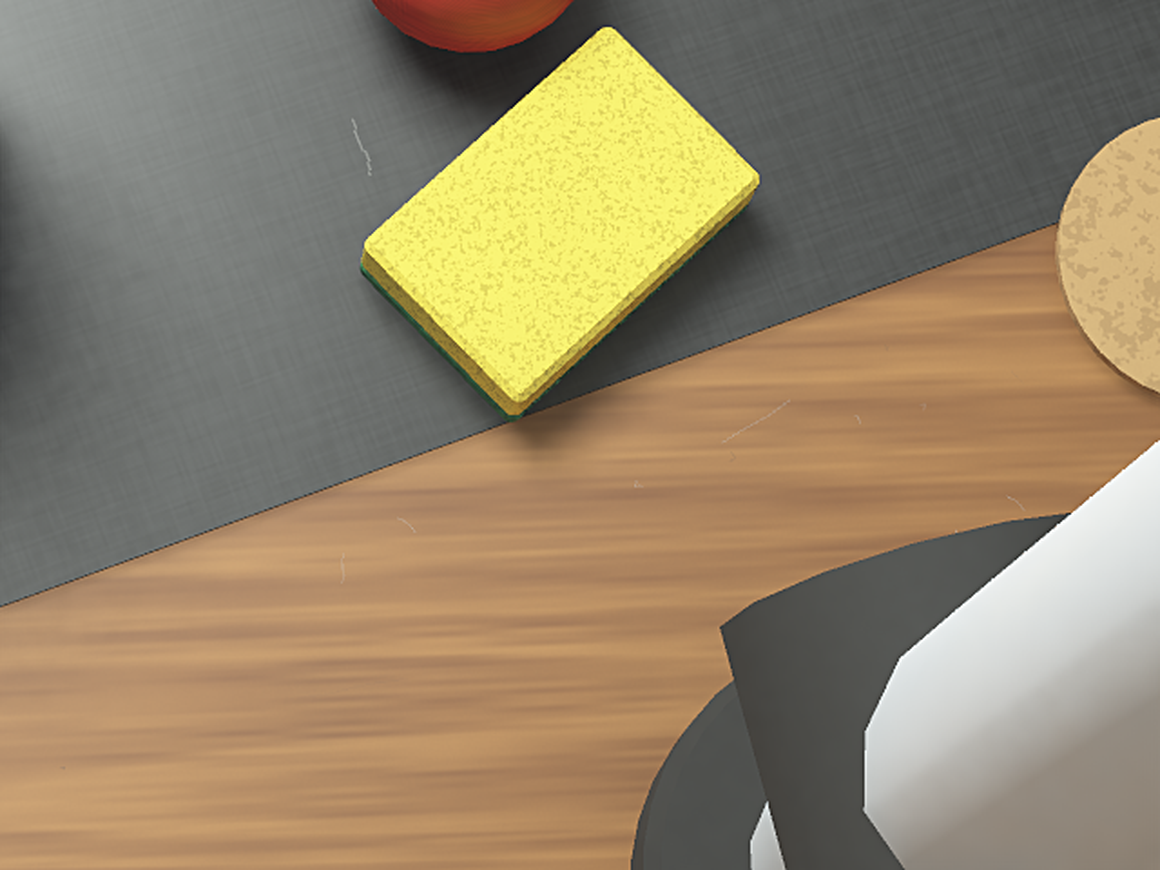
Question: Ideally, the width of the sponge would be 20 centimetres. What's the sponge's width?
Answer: around 6.2 centimetres

